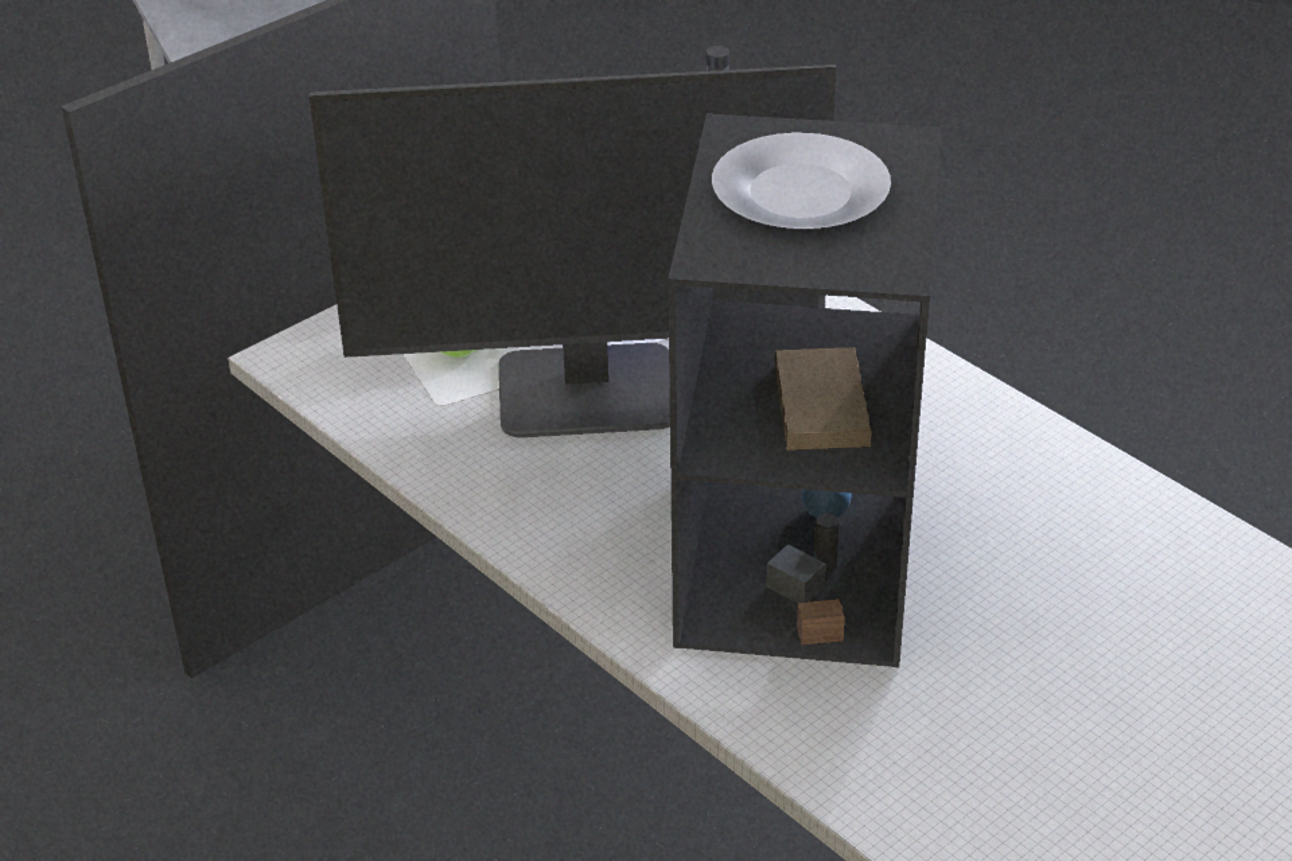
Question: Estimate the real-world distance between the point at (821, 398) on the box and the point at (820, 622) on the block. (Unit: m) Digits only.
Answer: 0.25

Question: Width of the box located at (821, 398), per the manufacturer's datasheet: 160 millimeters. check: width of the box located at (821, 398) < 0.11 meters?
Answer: No.

